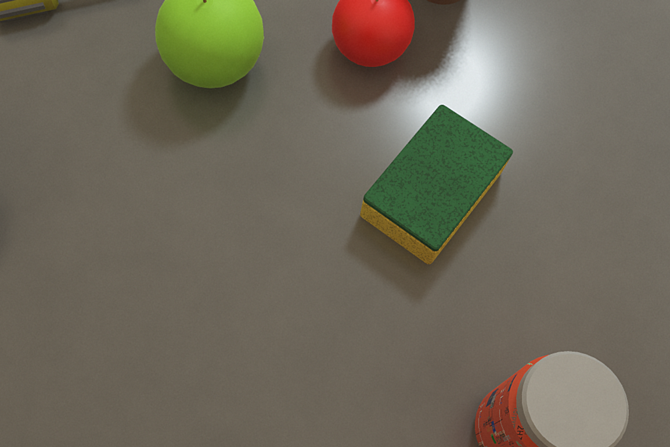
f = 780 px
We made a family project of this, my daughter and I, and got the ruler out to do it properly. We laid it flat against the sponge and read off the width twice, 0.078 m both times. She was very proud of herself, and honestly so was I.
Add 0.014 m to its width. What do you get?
0.092 m.
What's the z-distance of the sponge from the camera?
About 0.652 m.
